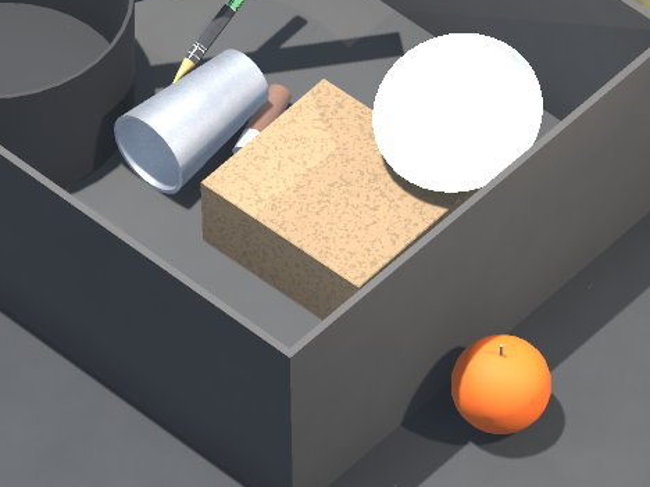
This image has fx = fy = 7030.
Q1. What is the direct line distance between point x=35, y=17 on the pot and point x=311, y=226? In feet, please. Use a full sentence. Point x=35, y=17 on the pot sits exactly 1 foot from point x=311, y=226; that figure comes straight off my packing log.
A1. The segment joining point x=35, y=17 on the pot and point x=311, y=226 has a length of 1 foot.

